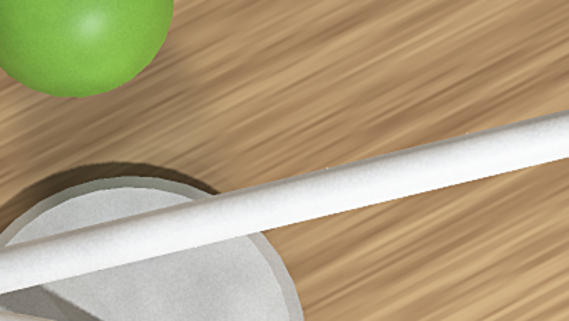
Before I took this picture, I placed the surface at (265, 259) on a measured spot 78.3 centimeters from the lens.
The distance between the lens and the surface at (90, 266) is 59.1 centimeters.
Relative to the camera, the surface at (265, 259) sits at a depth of 78.3 centimeters.
